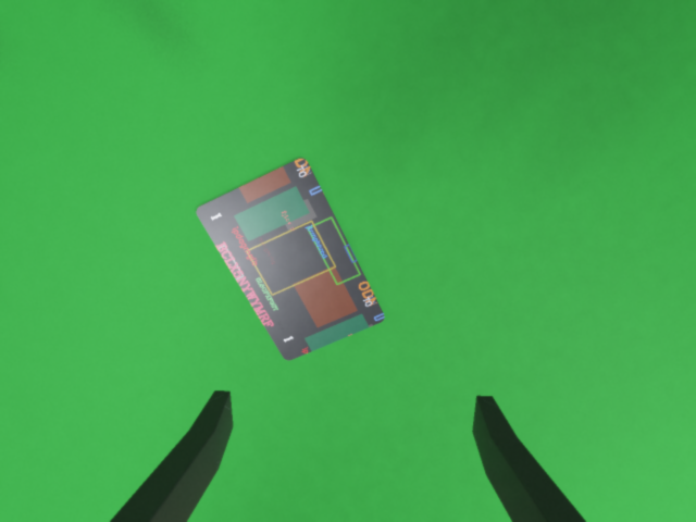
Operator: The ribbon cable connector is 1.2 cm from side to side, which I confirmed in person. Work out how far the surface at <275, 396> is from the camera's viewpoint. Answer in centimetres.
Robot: 26 centimetres
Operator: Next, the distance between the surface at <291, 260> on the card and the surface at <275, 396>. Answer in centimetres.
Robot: 7.5 centimetres
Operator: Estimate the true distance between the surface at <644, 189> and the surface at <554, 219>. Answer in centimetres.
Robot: 4 centimetres
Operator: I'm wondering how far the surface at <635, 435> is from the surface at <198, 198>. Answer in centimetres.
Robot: 25.3 centimetres
